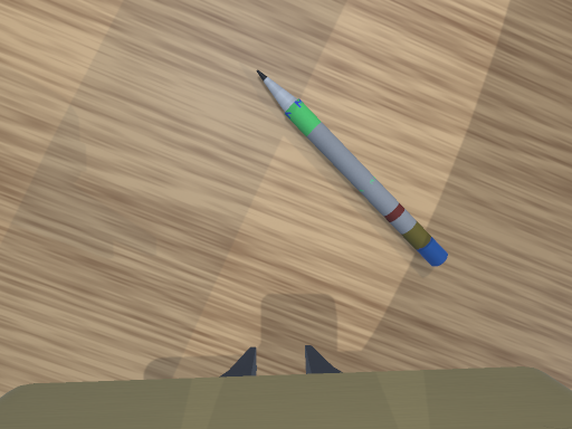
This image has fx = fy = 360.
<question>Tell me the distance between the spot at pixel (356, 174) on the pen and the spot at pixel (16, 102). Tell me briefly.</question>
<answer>Close to 16.9 cm.</answer>
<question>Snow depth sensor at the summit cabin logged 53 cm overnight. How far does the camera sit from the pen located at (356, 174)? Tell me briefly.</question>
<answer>Approximately 17.6 cm.</answer>
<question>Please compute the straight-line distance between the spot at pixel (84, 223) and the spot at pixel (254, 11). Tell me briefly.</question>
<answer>13.5 cm or so.</answer>
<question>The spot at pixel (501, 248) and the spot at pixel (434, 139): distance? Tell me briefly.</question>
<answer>6.9 cm or so.</answer>
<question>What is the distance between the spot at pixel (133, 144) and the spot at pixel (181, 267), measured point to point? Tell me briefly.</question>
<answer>Looks like 6.6 cm.</answer>
